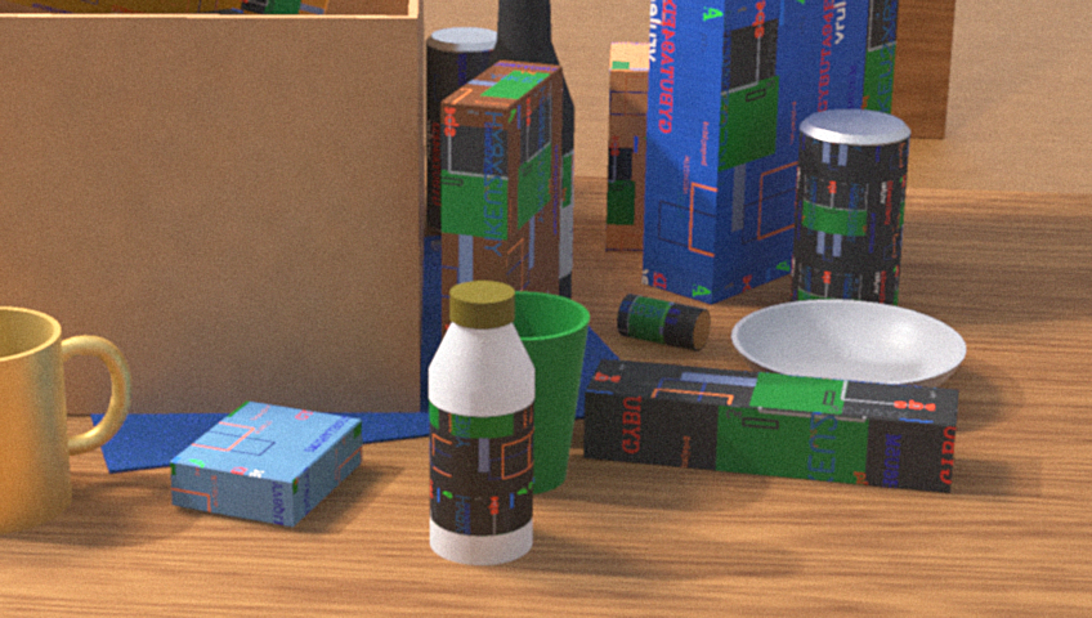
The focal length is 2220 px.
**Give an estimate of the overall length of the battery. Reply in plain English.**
around 54 millimetres

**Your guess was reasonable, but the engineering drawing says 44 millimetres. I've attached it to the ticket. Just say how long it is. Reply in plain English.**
44 millimetres.

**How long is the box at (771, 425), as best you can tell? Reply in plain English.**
154 millimetres.

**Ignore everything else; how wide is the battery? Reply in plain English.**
20 millimetres

